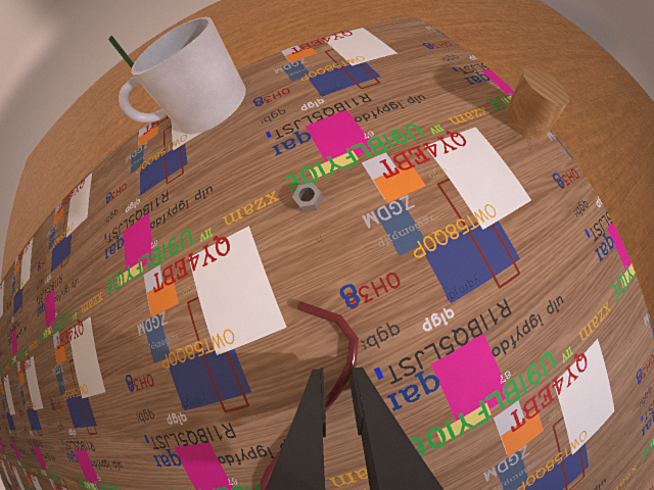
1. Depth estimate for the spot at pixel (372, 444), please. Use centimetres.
8.2 centimeters
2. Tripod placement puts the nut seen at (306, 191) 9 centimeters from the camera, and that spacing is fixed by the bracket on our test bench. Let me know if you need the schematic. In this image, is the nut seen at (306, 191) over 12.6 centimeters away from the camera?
no
